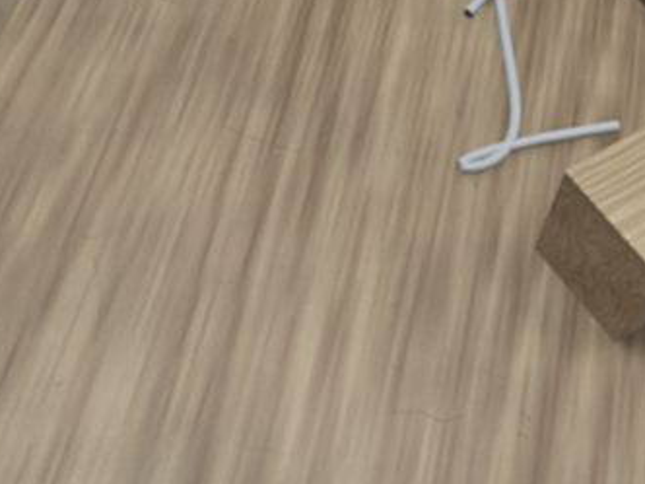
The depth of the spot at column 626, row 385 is 328 millimeters.
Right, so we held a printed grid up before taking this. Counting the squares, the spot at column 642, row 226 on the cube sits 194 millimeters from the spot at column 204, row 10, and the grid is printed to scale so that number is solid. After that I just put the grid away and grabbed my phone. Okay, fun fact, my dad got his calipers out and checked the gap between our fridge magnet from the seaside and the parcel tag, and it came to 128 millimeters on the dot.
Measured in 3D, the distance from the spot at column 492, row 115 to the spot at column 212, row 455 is 169 millimeters.
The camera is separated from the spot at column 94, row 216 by 356 millimeters.
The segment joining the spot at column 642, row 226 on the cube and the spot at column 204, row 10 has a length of 194 millimeters.
